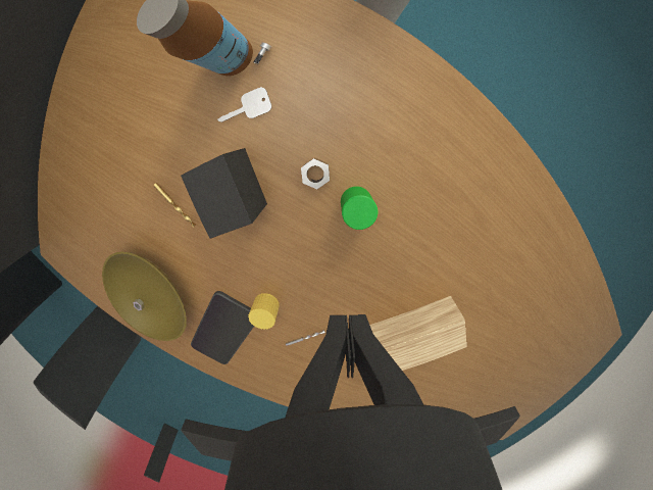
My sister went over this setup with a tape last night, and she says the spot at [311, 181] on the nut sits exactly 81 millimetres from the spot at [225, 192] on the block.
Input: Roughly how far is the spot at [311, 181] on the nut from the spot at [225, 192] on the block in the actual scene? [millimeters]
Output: 81 millimetres
